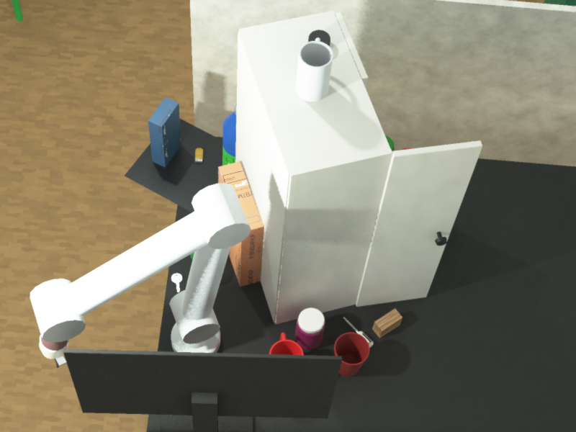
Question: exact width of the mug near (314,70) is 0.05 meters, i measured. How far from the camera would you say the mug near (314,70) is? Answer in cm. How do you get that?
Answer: Real size = 5.0 cm, as given
Endpoints: (297, 67), (330, 71)
Size in pixels = sqrt((330 - 297)^2 + (71 - 67)^2) = 33 px
Focal length ≈ 1070 px
Distance from the camera = focal length * real size / size in pixels = 1070 * 5.0 / 33 = 162.1 cm
